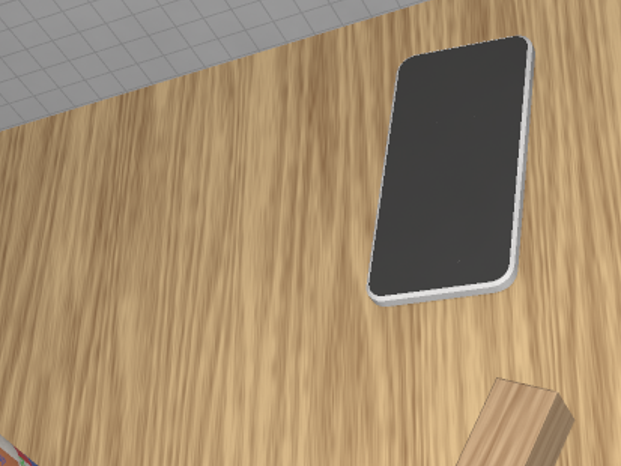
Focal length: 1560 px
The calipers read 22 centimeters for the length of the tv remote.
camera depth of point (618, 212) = 73 centimeters
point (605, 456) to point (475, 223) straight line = 15 centimeters
